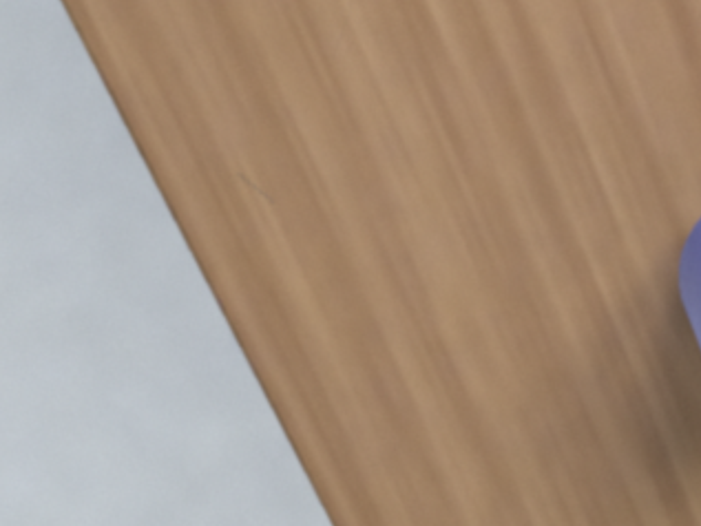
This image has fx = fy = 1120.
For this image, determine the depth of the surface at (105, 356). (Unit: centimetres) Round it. 97 centimetres
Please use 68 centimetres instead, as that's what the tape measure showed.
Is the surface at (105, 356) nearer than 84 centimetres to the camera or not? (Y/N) Y
